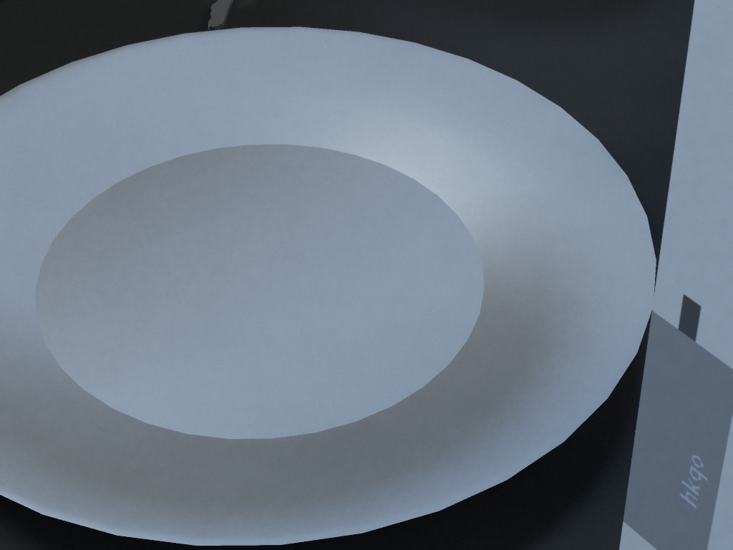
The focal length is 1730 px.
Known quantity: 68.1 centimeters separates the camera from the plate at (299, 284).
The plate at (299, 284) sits 68.1 centimeters from the camera.
